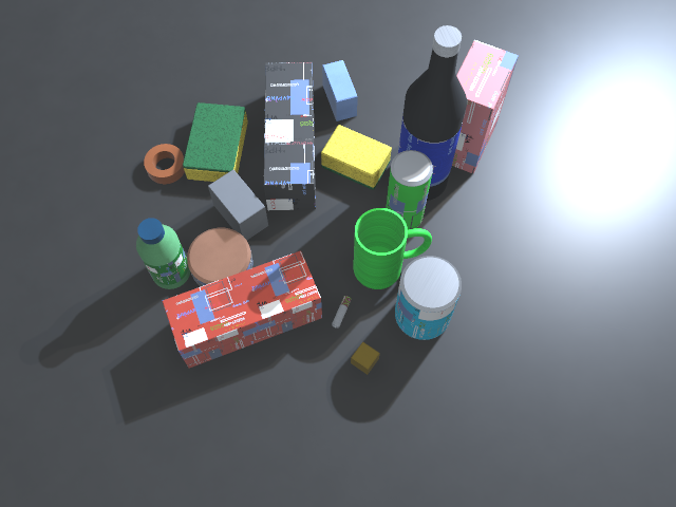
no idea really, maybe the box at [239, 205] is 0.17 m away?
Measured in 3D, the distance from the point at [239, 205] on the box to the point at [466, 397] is 0.388 m.
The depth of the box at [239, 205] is 1.021 m.
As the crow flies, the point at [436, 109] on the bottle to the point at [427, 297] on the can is 0.223 m.
